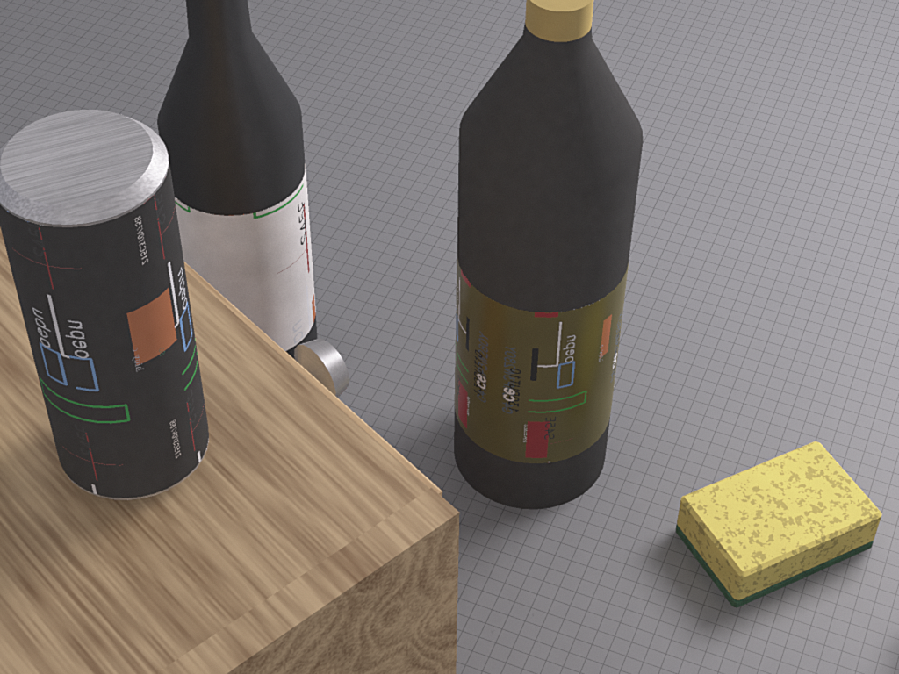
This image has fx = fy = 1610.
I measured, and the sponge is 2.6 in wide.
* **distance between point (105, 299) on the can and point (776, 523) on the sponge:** 19.2 in
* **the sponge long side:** 3.9 in
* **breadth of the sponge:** 2.6 in
